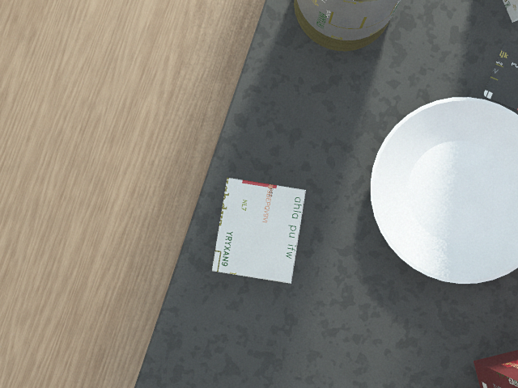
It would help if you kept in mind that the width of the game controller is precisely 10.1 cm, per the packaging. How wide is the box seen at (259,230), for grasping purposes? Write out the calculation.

Depth ≈ 76.7 cm
Edges: (219, 224), (298, 236)
Apparent size = sqrt((298 - 219)^2 + (236 - 224)^2) = 80 px
Focal length ≈ 920 px
Actual size = depth * apparent size / focal length = 76.7 * 80 / 920 = 6.7 cm
